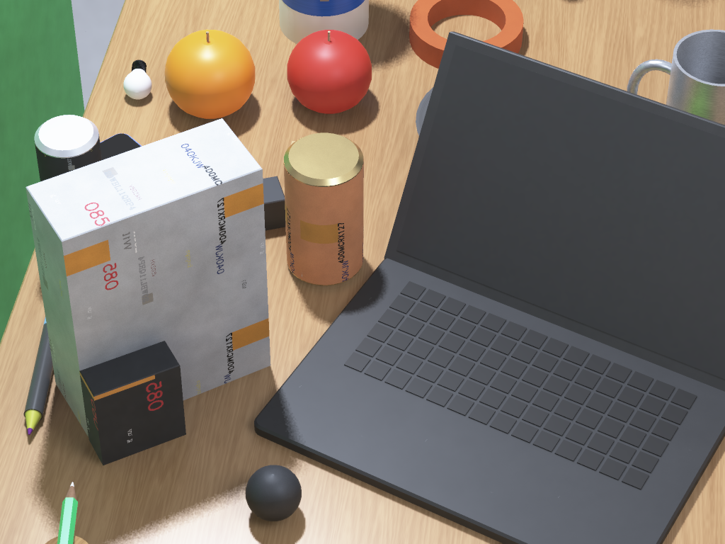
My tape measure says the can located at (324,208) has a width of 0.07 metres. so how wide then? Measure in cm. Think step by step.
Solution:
Real span = 7.0 cm (as stated)
Answer: 7.0 cm
